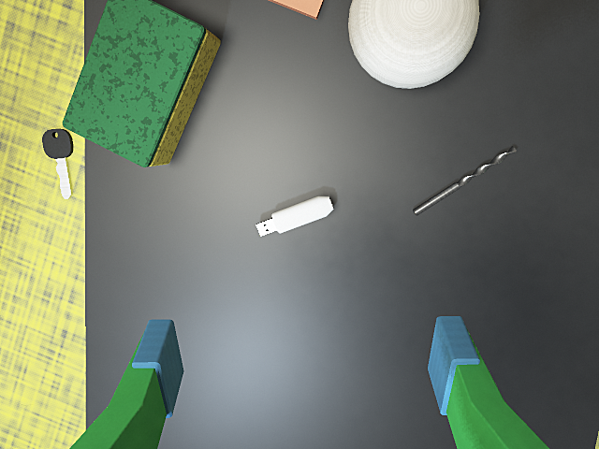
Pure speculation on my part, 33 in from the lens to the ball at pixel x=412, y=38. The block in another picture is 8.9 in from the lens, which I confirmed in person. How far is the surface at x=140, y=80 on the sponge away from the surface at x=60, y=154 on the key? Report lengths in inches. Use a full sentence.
The distance from the surface at x=140, y=80 on the sponge to the surface at x=60, y=154 on the key is 3.6 in.
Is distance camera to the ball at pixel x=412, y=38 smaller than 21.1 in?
Yes.
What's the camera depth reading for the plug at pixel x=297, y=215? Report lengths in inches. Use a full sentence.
The range from the camera to the plug at pixel x=297, y=215 is 11.7 in.
